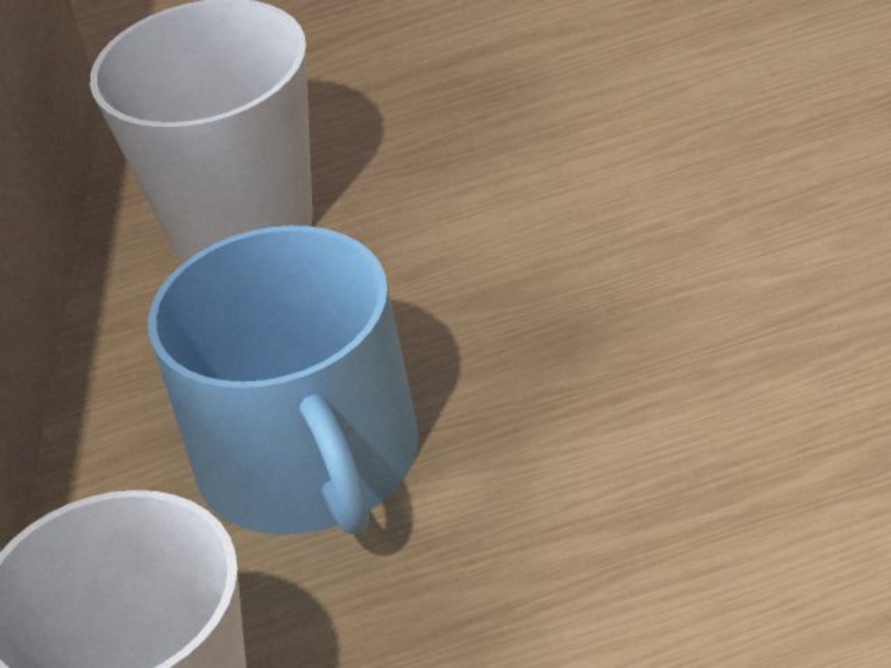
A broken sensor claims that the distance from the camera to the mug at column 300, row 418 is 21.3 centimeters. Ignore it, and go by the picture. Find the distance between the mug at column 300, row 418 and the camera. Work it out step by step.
Physical size ≈ 8.6 cm
Edges: (174, 410), (402, 361)
Apparent size = sqrt((402 - 174)^2 + (410 - 361)^2) = 233 px
Focal length ≈ 2100 px
Depth = focal length * physical size / apparent size = 2100 * 8.6 / 233 = 77.5 cm
